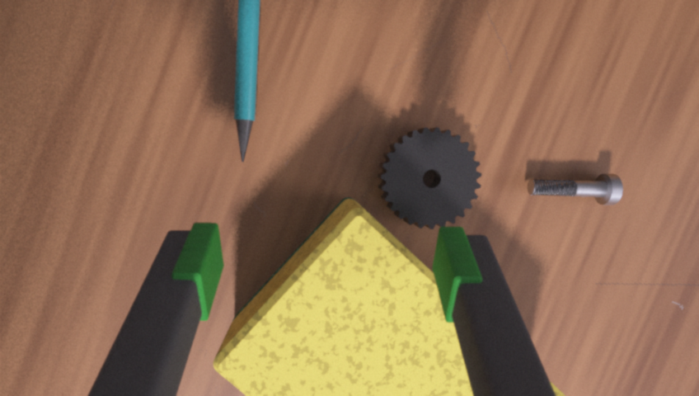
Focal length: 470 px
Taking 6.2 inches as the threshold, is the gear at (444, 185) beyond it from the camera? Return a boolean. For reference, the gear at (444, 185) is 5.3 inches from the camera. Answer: false
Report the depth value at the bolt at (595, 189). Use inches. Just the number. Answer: 5.5
